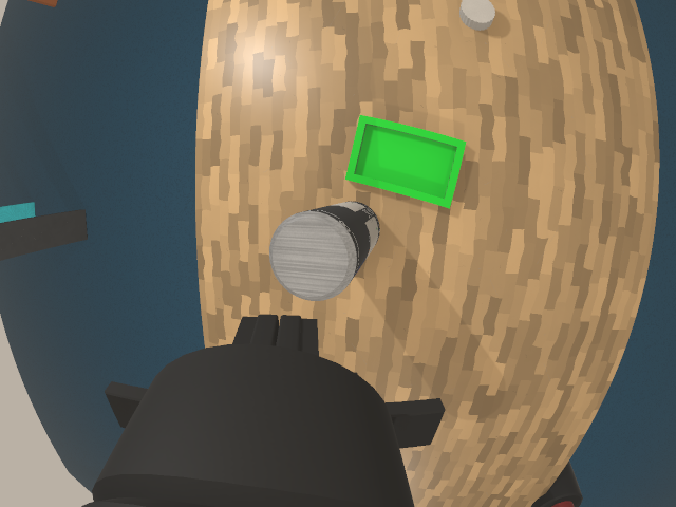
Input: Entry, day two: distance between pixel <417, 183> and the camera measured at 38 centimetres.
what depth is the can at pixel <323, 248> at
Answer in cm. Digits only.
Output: 23.6
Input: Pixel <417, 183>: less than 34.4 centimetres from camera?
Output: no
